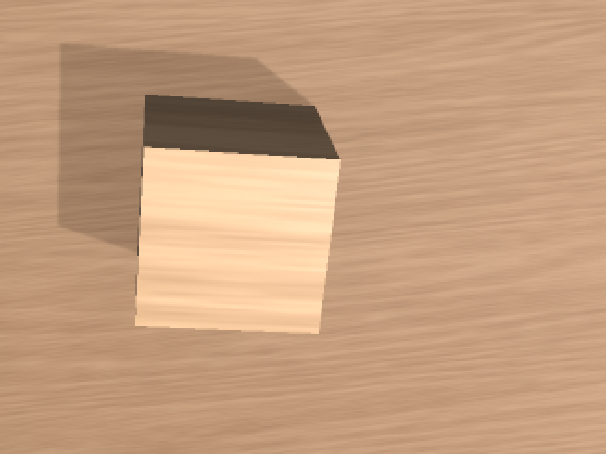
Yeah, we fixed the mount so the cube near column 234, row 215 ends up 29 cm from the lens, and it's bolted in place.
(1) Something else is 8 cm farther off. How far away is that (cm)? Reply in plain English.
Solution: It works out to 37 cm.
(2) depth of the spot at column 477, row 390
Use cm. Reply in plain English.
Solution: Seen from the camera, the spot at column 477, row 390 lies at a depth of 38 cm.
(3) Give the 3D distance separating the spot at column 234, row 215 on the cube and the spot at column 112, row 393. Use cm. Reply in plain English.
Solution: A string stretched from the spot at column 234, row 215 on the cube to the spot at column 112, row 393 would measure 10.4 cm.
